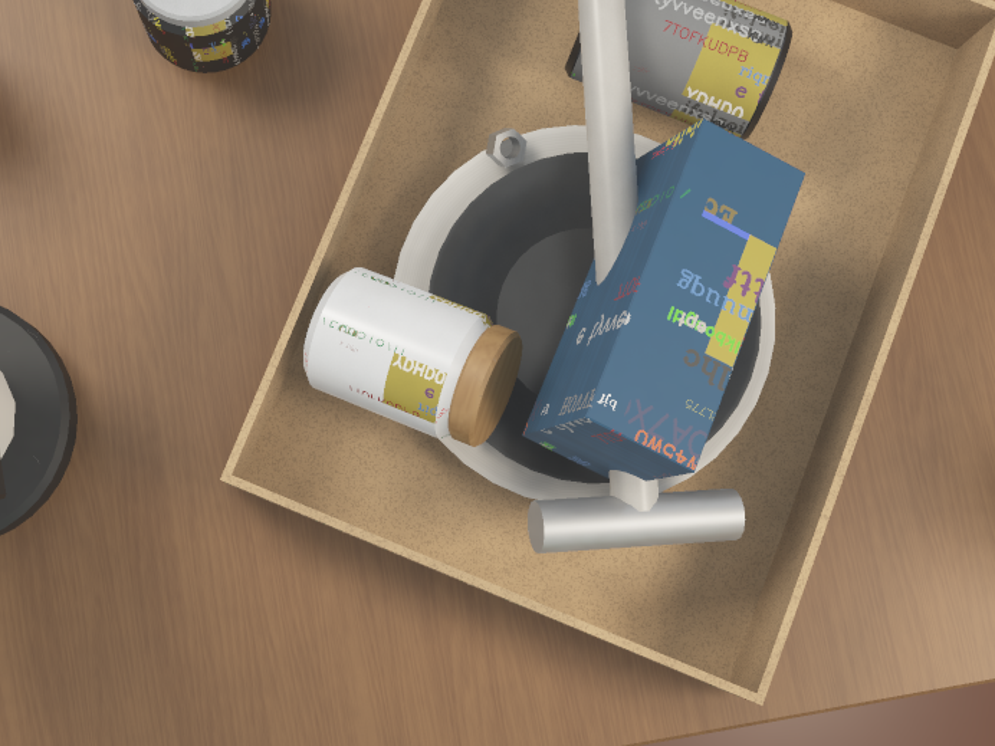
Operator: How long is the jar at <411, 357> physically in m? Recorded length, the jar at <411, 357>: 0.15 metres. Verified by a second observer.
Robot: 0.15 meters
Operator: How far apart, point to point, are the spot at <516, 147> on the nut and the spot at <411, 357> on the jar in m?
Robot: 0.209 meters
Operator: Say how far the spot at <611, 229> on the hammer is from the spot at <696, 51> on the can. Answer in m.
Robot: 0.152 meters
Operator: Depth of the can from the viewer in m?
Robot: 1.261 meters
